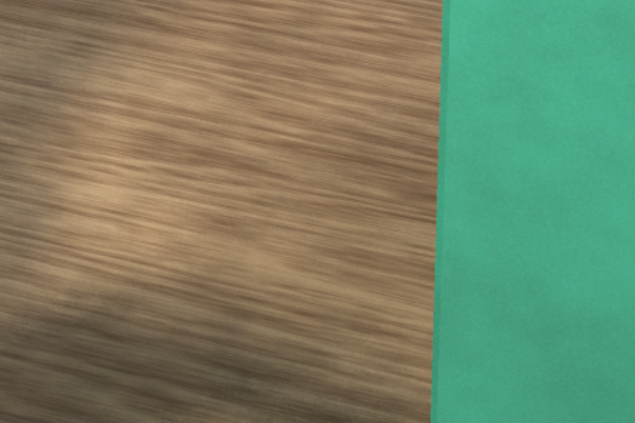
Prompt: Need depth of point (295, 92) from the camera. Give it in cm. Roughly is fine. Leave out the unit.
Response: 111

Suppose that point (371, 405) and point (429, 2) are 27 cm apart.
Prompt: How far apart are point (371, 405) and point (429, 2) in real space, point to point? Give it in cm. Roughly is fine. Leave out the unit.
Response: 27

